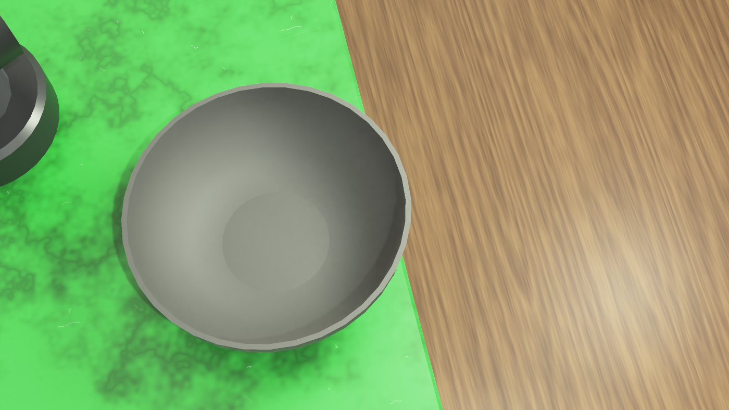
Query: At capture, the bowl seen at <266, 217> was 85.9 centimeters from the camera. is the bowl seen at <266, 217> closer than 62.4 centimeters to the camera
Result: No
